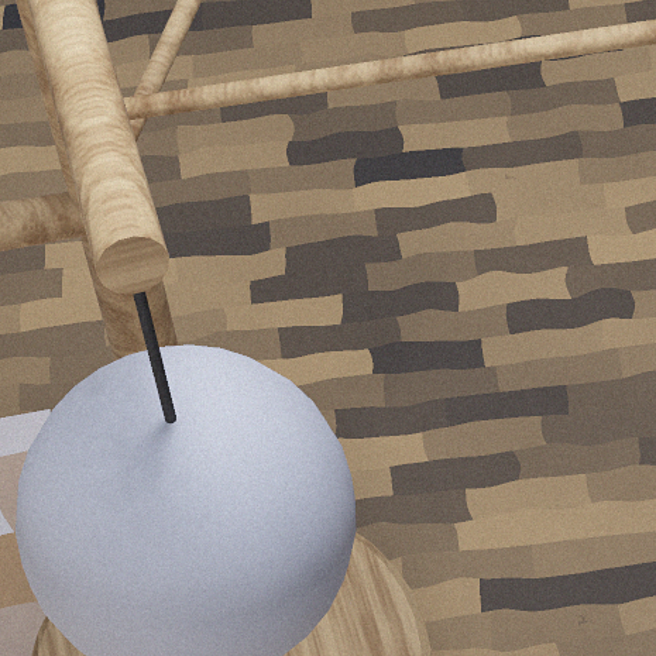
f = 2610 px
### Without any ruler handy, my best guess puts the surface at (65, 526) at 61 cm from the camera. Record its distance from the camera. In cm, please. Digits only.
41.5

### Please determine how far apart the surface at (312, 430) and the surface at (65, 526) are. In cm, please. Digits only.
4.3

